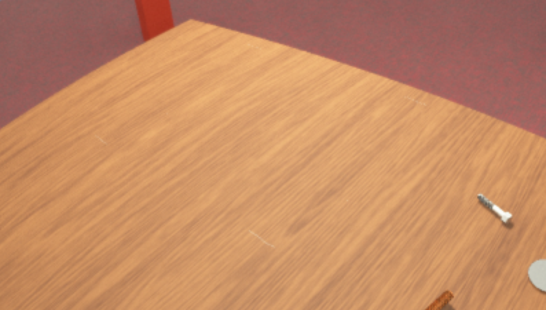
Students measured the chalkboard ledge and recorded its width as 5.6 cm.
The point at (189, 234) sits 31 cm from the camera.
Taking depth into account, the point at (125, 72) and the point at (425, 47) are 190 cm apart.
